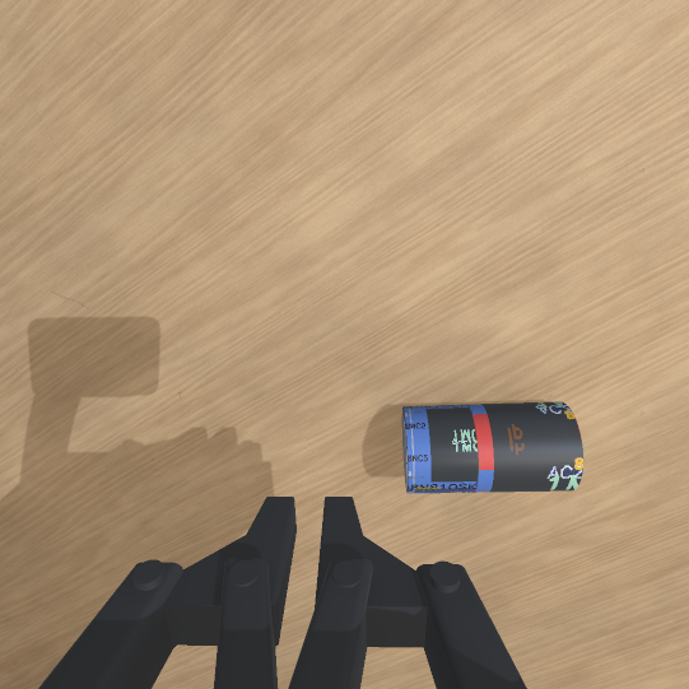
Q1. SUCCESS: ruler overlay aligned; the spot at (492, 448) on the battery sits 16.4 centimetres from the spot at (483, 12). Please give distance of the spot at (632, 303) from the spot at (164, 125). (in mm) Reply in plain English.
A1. The distance from the spot at (632, 303) to the spot at (164, 125) is 209 millimetres.

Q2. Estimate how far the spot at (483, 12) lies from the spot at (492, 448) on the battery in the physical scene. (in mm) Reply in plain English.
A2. A straight line from the spot at (492, 448) on the battery to the spot at (483, 12) would be 164 millimetres long.

